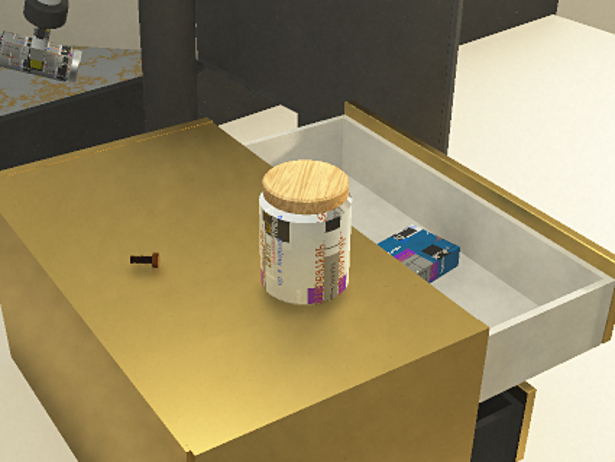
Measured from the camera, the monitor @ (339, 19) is 136 centimeters away.
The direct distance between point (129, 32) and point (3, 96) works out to 61 centimeters.
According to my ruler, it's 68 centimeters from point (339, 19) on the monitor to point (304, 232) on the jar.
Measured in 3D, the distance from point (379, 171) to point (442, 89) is 15 centimeters.
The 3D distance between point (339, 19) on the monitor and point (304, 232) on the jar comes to 68 centimeters.
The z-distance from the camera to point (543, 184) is 171 centimeters.
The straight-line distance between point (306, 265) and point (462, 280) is 35 centimeters.
